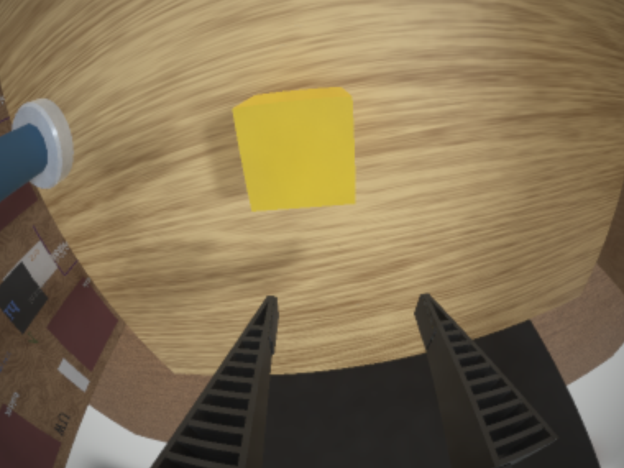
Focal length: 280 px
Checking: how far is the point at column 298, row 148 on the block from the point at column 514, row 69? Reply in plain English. Looks like 7.3 in.
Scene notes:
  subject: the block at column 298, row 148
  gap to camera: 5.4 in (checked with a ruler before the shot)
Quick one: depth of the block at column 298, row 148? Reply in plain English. 5.4 in, going by the figure you gave.
